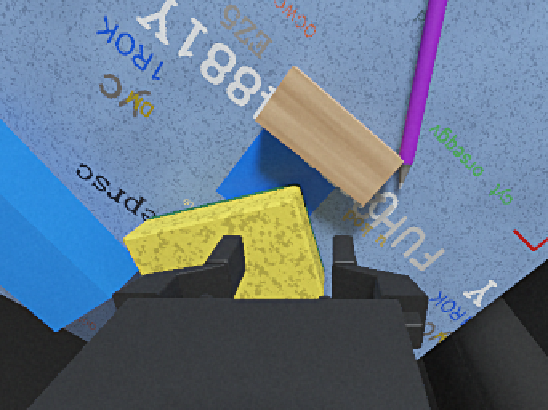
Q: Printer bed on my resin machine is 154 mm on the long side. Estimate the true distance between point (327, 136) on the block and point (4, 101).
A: Around 204 mm.
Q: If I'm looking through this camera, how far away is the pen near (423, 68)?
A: 183 mm from the camera.
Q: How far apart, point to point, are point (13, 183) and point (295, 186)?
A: That's roughly 167 mm.
